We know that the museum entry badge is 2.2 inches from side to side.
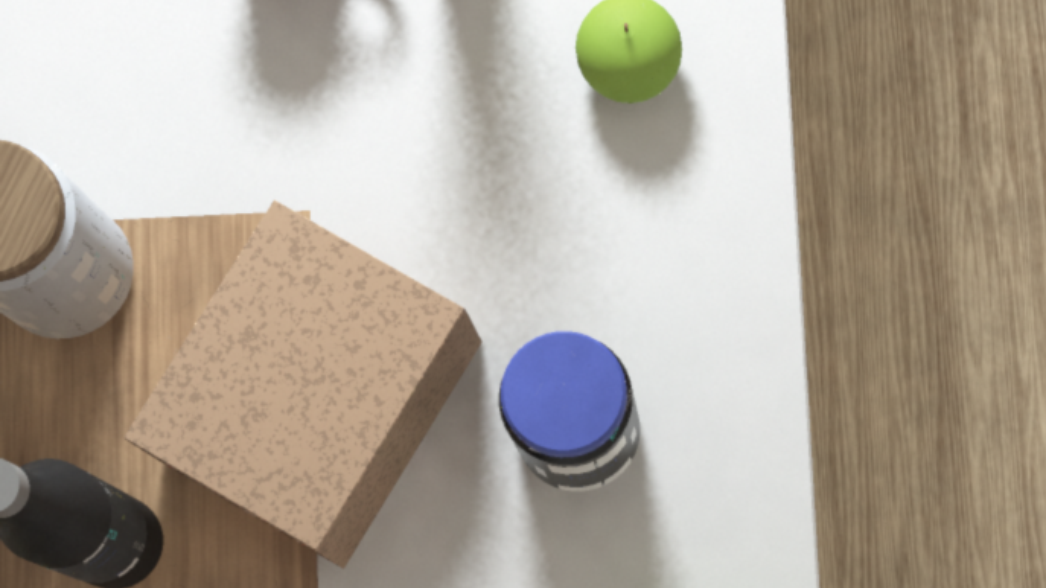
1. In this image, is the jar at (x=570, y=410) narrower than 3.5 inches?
yes
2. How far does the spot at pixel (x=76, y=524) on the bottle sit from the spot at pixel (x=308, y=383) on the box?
About 6.3 inches, straight-line.
